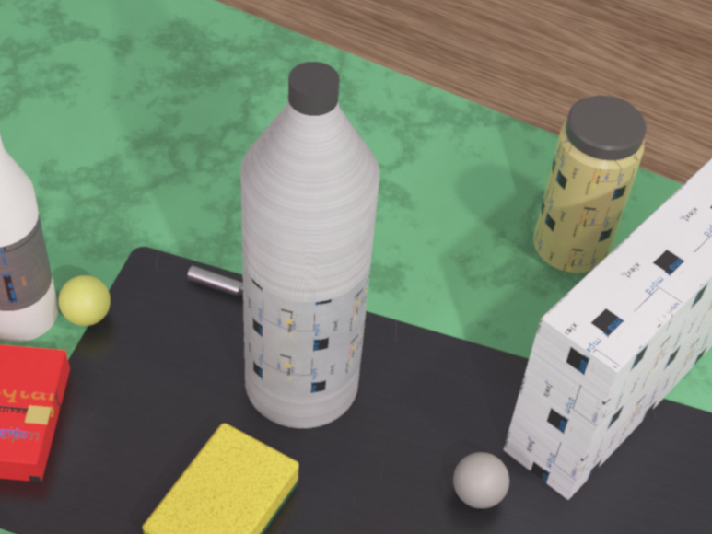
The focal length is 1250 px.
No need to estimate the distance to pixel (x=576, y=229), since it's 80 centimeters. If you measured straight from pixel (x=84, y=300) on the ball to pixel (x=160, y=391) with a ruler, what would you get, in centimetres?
7 centimeters.

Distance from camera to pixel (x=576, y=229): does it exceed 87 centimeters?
No.

